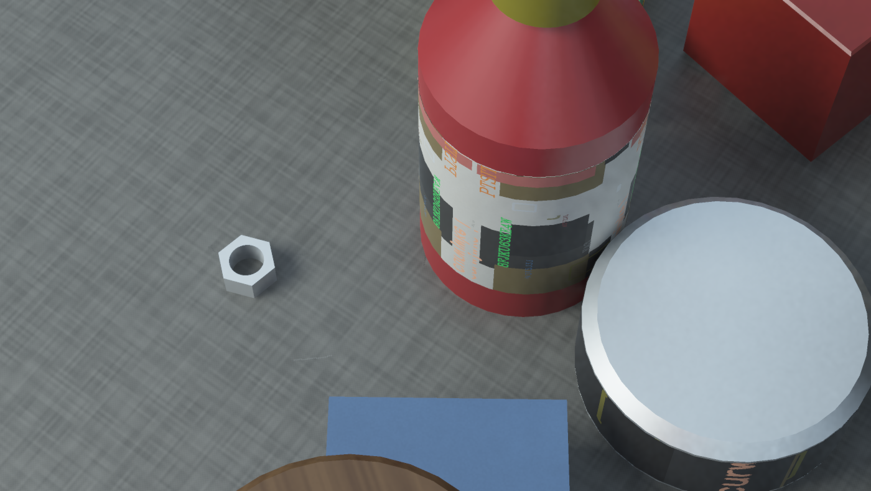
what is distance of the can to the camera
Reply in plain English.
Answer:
That's 45 centimeters.
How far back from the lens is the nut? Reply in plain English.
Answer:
50 centimeters or so.
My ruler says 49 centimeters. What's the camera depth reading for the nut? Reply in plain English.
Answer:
That's 49 centimeters.
